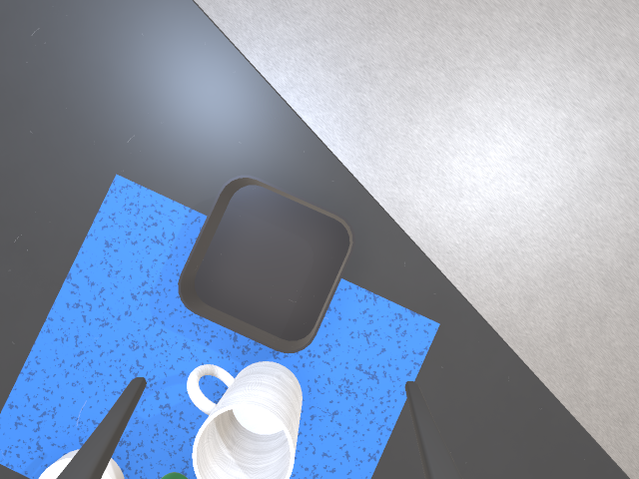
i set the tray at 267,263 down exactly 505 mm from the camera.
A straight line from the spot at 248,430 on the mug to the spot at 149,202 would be 351 mm long.
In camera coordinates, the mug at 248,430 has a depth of 494 mm.
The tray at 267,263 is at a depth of 505 mm.
